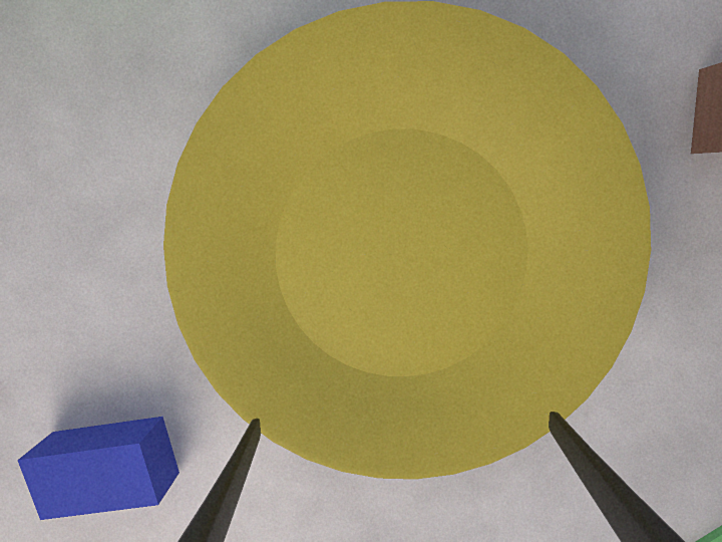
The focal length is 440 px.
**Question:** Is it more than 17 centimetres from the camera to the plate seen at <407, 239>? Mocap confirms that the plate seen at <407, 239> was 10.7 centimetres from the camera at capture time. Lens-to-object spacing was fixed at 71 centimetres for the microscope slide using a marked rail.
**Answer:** No.

